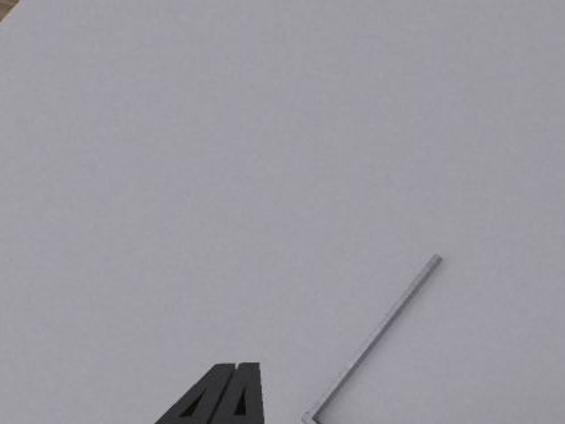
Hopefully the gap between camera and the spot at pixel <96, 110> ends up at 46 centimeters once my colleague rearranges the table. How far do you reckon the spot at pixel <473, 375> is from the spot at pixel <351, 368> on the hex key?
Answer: approx. 3.9 centimeters
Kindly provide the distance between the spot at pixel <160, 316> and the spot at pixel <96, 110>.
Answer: approx. 14.6 centimeters
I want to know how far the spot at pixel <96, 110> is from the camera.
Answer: approx. 33.1 centimeters
